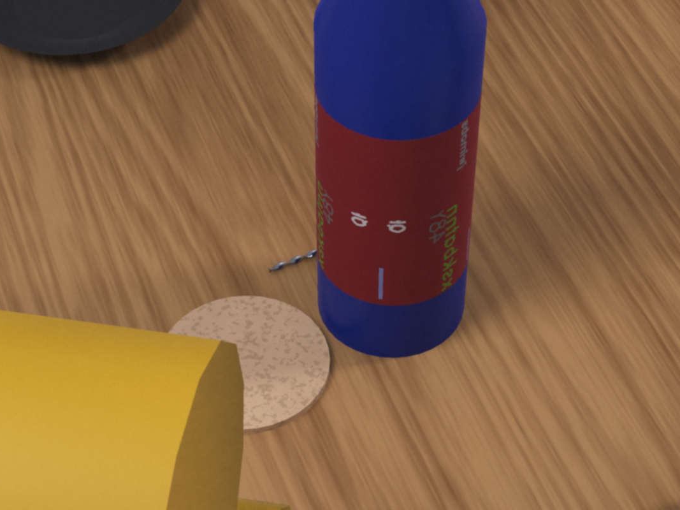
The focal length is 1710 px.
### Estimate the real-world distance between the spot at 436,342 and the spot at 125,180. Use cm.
20.6 cm

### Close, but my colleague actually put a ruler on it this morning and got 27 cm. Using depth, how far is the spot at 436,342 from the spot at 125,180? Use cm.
27 cm

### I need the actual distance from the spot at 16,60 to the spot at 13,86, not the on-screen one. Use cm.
3.1 cm

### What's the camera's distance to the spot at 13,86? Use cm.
130.8 cm

